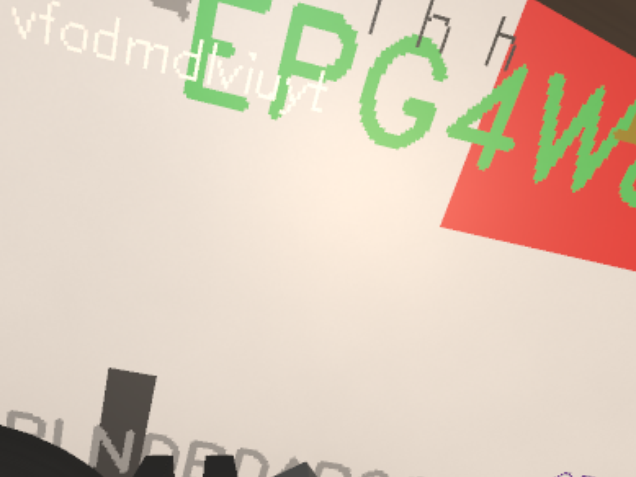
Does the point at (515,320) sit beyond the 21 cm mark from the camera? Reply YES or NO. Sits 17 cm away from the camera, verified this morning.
NO.

